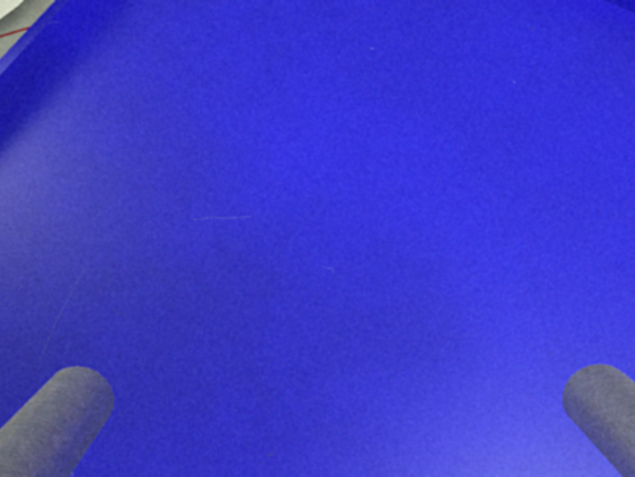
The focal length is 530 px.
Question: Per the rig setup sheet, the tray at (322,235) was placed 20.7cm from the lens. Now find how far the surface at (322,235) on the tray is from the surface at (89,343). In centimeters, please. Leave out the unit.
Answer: 9.7

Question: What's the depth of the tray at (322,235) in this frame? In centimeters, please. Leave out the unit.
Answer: 20.7

